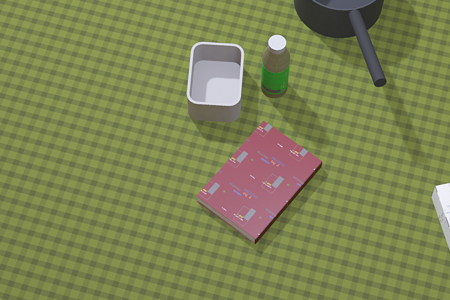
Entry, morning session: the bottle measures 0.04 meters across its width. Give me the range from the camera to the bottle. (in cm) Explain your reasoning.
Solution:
True span ~ 4.0 cm (your figure)
Opposite edges: (261, 65), (289, 67)
Span in pixels = sqrt((289 - 261)**2 + (67 - 65)**2) = 28 px
Focal length ~ 1320 px
Distance from the camera = focal length * true span / span in pixels = 1320 * 4.0 / 28 = 188.6 cm
